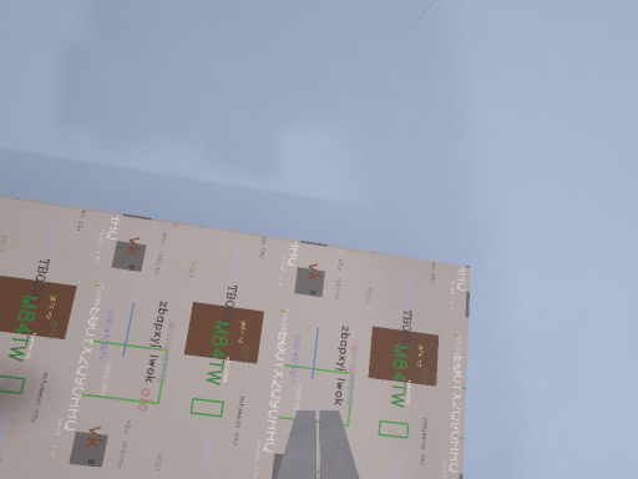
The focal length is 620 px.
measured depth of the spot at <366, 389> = 194 millimetres
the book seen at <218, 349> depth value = 190 millimetres
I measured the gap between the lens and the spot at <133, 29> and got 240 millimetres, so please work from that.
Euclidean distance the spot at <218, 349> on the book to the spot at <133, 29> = 133 millimetres
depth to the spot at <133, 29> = 240 millimetres
